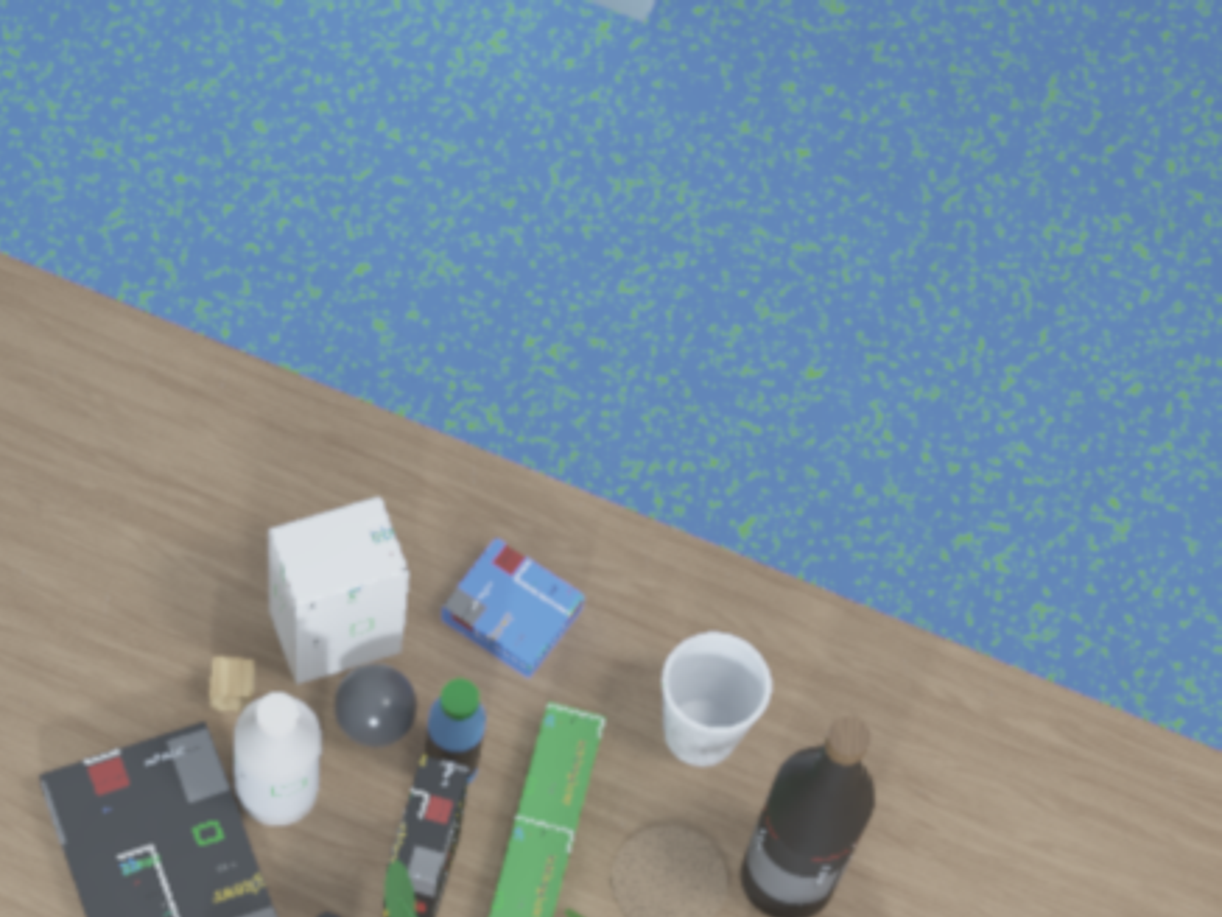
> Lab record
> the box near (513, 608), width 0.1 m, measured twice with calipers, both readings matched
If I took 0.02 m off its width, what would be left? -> 0.08 m.
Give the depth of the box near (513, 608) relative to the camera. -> 2.98 m.
